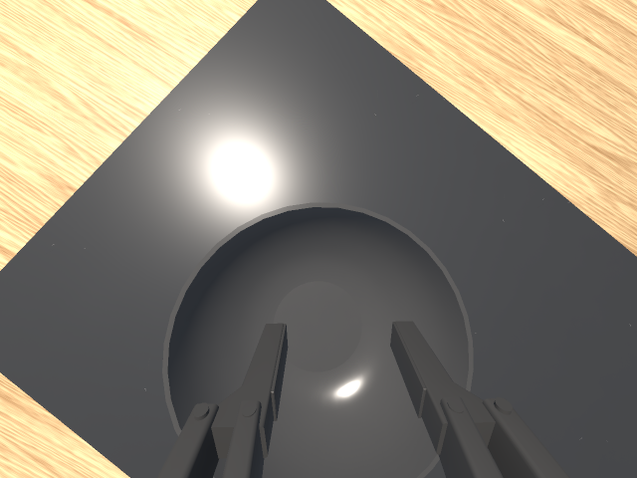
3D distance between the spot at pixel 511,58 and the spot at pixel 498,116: 61 mm.
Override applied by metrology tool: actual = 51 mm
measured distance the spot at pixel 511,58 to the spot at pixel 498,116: 51 mm.
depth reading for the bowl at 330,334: 169 mm.
